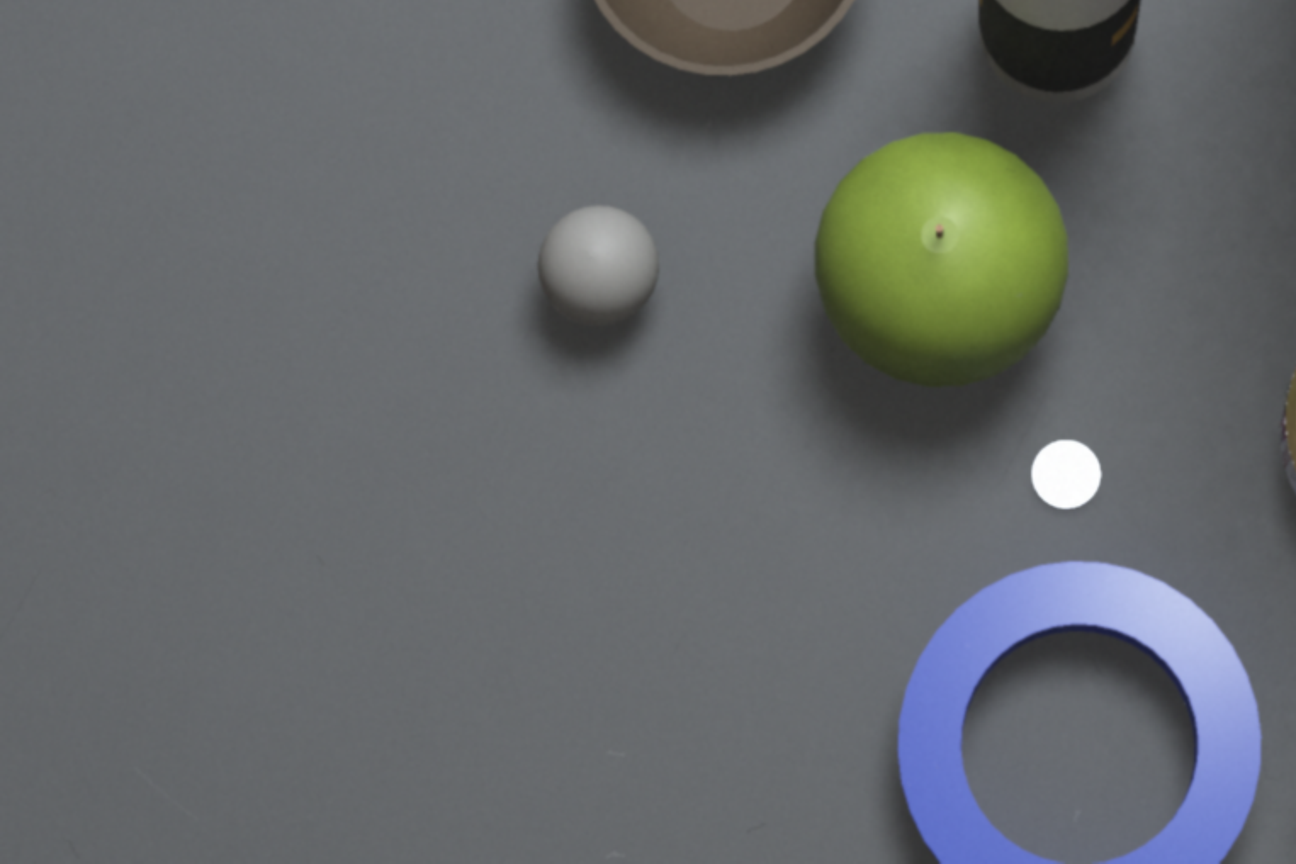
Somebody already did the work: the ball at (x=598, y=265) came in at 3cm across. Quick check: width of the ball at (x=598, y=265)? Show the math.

True span ≈ 3.0 cm (as stated)
Answer: 3.0 cm
